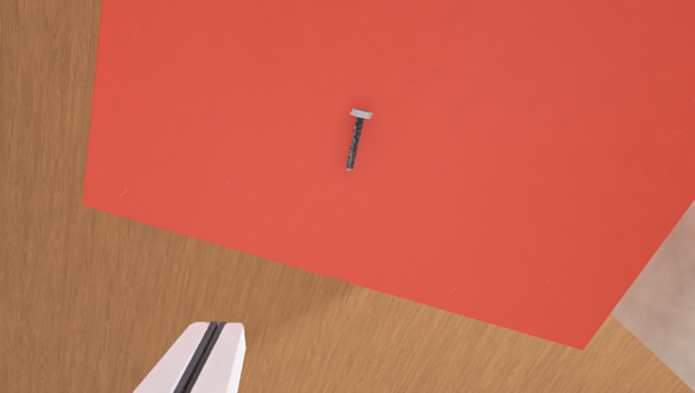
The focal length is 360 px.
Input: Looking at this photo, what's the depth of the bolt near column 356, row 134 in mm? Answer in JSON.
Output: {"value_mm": 315}
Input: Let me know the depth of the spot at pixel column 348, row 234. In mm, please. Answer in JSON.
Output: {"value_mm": 365}
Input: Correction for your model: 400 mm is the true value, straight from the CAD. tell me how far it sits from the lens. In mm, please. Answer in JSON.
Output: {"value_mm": 400}
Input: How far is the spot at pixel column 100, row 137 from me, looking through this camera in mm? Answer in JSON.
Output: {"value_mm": 358}
